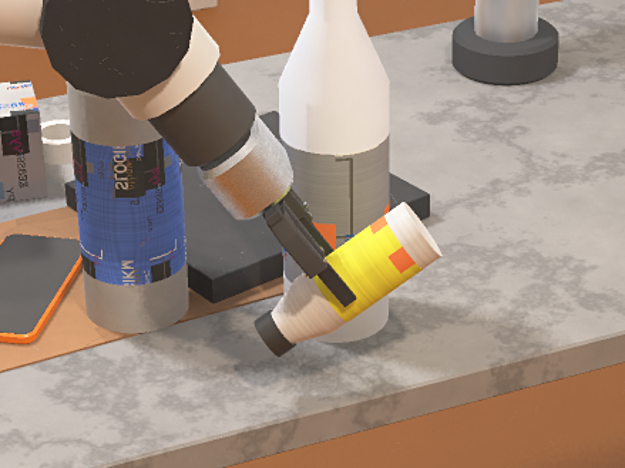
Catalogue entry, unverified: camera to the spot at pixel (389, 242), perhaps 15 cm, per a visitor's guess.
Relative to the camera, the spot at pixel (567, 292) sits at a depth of 145 cm.
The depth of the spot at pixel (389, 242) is 128 cm.
